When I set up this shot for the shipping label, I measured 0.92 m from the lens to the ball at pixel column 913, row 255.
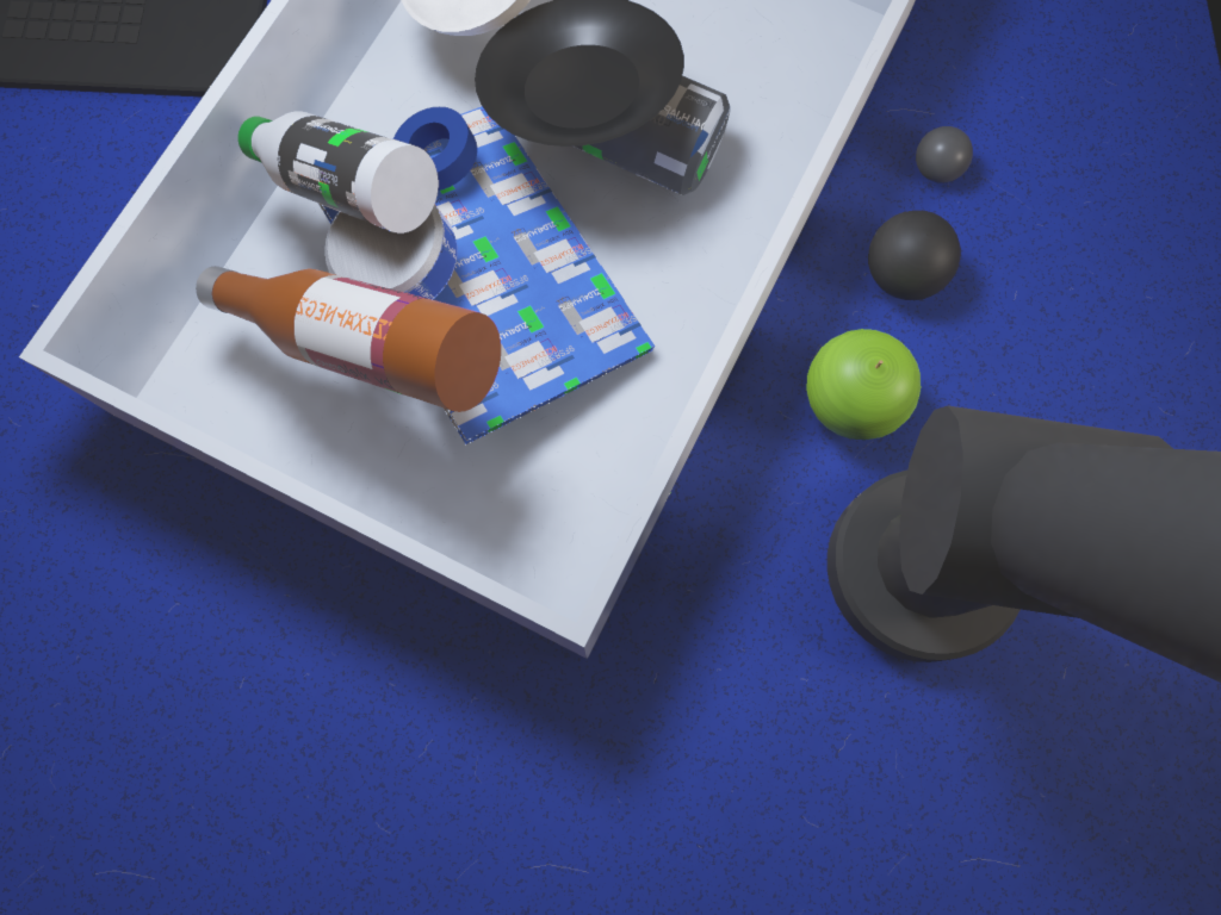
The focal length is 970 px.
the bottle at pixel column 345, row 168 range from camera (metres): 0.78
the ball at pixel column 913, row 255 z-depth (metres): 0.92
